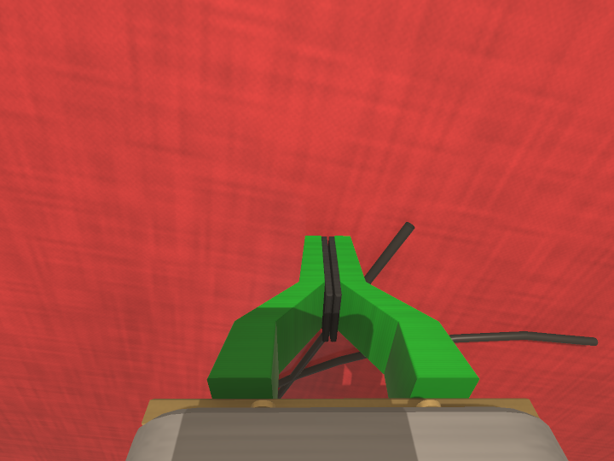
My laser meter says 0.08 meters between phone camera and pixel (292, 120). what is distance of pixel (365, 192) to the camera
0.091 meters.
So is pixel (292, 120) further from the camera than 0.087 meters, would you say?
nope
